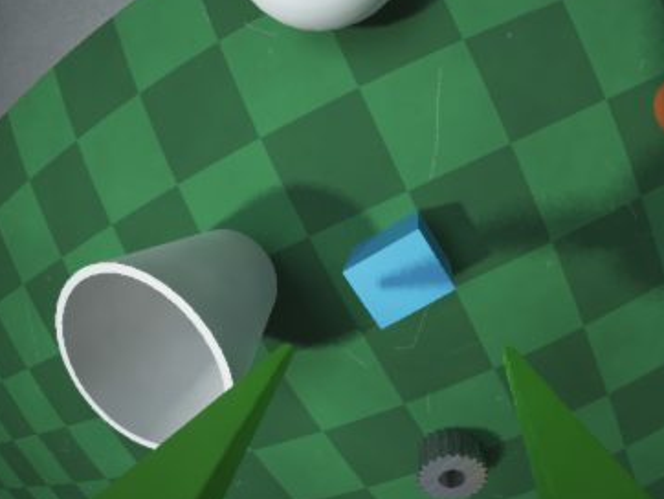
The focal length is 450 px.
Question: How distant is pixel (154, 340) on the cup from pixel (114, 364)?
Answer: ~2.6 centimetres

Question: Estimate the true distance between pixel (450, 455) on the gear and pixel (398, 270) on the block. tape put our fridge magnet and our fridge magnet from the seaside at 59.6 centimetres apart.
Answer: ~10.7 centimetres

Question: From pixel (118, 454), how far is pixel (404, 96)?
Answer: ~30.3 centimetres

